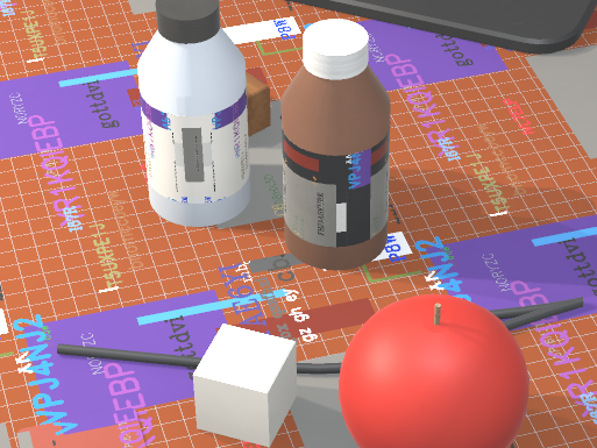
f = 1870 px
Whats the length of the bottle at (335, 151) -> 0.125 m
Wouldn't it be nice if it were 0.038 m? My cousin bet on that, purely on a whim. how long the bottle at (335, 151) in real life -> 0.125 m
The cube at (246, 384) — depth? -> 0.814 m
